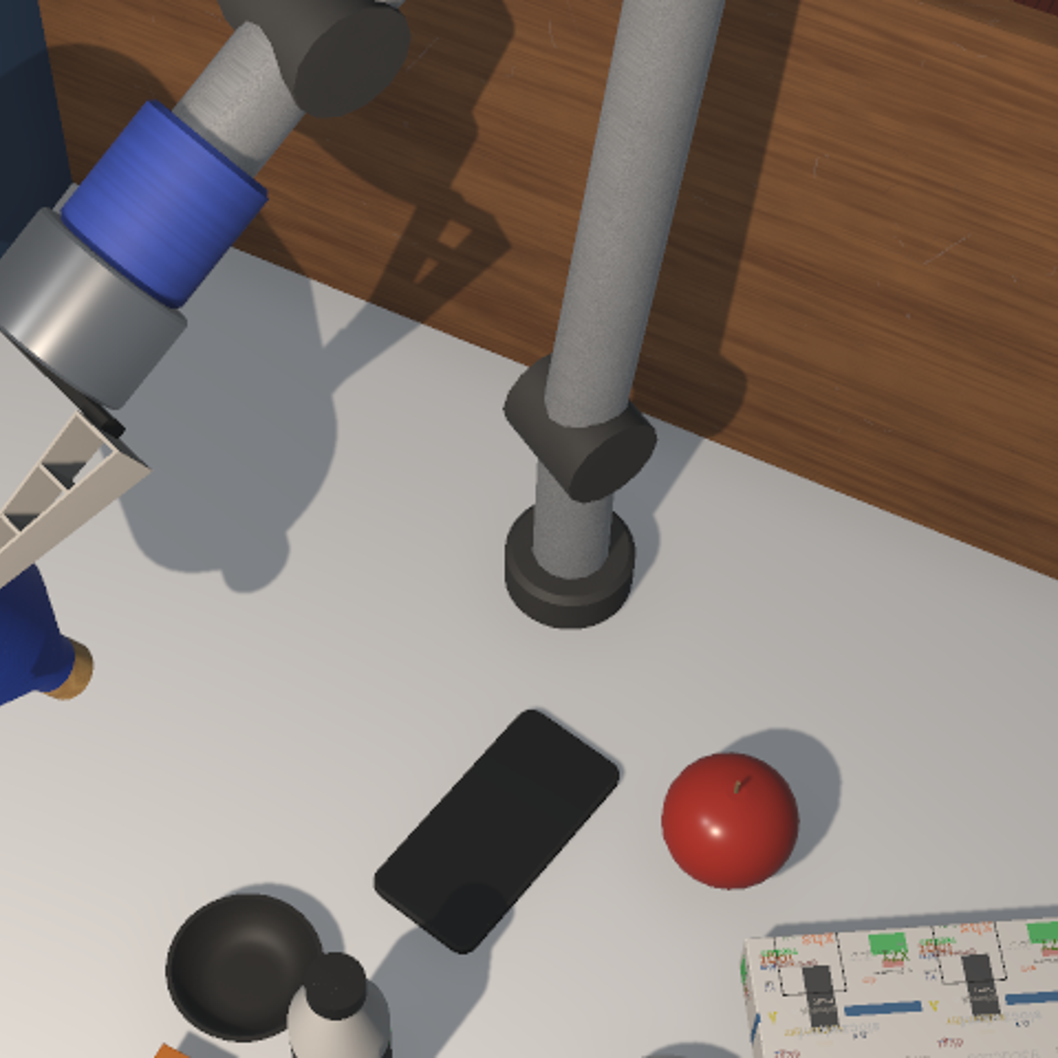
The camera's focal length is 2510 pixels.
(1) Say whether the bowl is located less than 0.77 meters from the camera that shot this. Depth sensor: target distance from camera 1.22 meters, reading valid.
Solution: No
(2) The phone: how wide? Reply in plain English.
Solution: Measured across, the phone comes to 0.06 meters.
